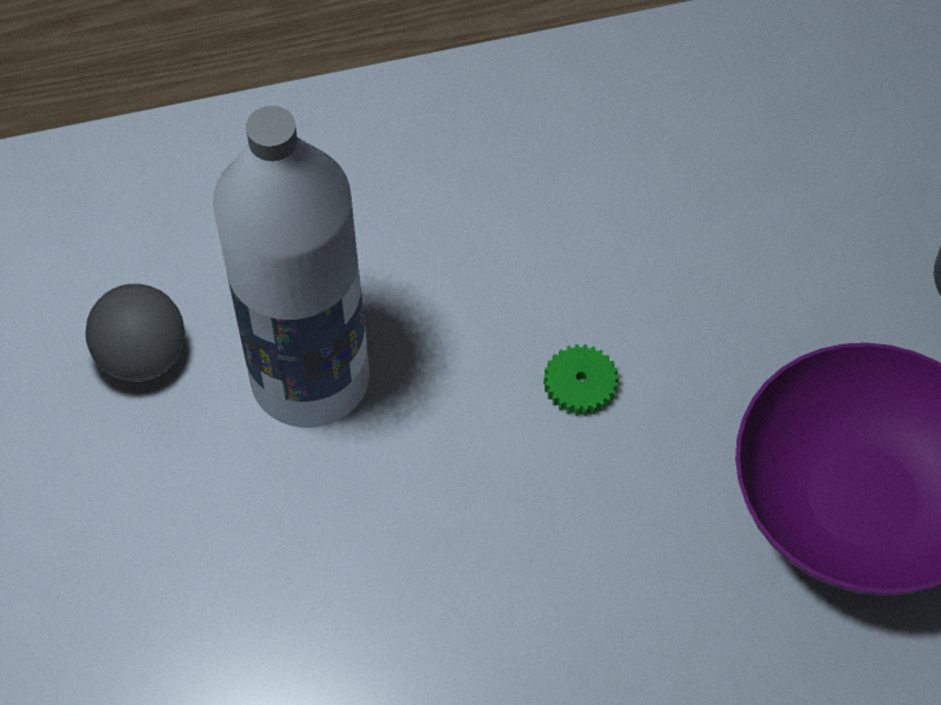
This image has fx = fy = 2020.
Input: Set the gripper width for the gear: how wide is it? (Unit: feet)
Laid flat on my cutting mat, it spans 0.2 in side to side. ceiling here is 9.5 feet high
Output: About 0.2 feet, going by the photo. Is 0.2 in a typo?
